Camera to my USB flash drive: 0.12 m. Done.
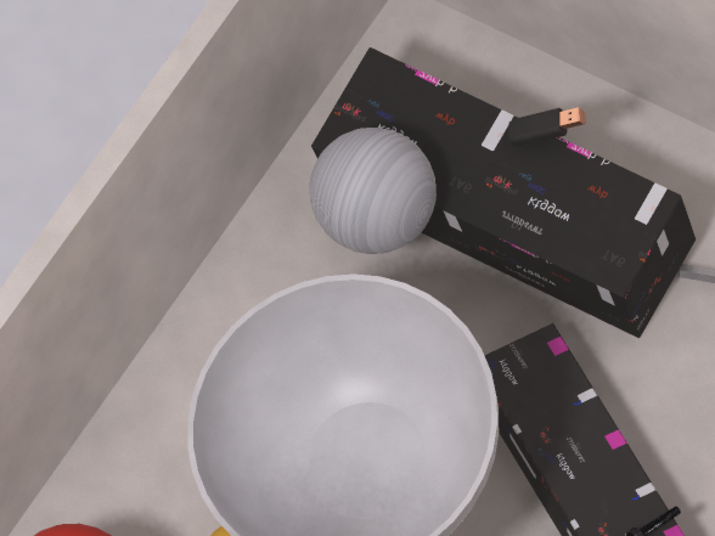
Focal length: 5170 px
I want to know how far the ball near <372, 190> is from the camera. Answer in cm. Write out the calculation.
Real span: about 6.5 cm
Edge pixels: (310, 190), (435, 190)
Apparent span = 435 - 310 = 125 px
Distance = focal length * real span / apparent span = 5170 * 6.5 / 125 = 268.8 cm
